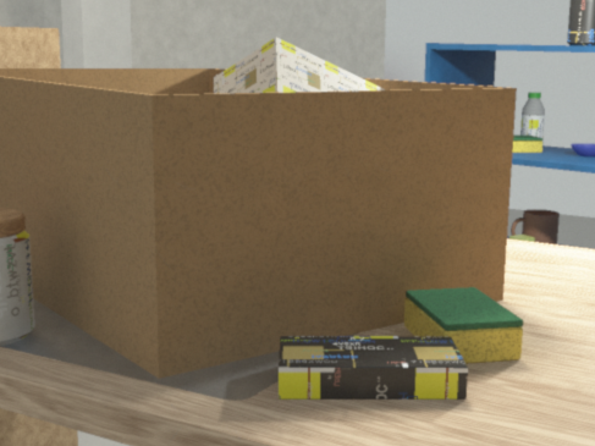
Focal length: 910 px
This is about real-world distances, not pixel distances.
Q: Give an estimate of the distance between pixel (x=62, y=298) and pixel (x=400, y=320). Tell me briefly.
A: Estimated: 321 mm.
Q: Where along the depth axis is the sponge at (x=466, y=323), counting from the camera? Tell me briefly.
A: Depth: 743 mm.
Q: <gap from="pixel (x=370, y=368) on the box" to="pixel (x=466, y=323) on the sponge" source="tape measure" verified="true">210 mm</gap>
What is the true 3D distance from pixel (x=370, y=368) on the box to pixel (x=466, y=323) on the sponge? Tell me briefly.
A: Using the given value, 210 mm.
